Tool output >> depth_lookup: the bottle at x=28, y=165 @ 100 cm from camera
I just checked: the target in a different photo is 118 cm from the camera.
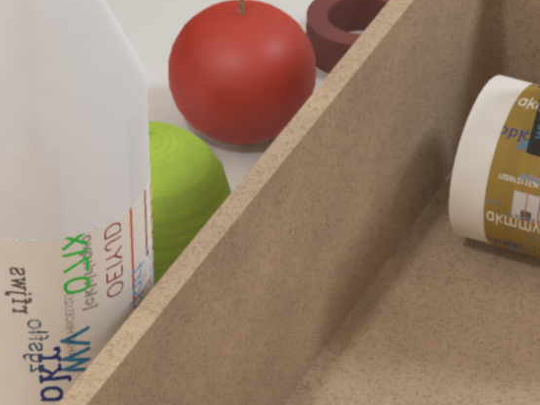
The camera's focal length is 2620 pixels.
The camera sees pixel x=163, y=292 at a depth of 105.3 cm.
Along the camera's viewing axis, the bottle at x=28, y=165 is 100 cm out.
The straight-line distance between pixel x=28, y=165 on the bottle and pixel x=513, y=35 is 42.5 cm.
